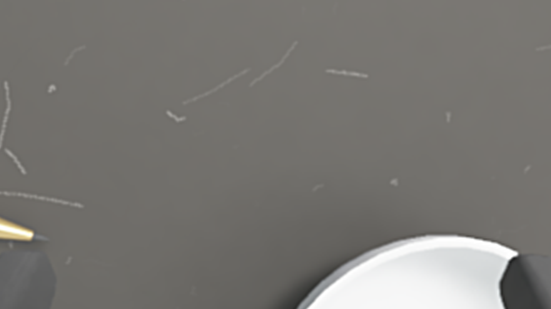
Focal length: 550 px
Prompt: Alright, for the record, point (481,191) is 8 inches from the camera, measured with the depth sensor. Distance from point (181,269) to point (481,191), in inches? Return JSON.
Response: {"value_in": 4}

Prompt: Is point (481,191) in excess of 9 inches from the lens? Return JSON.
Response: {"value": false}

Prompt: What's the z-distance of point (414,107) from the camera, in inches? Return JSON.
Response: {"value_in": 7}

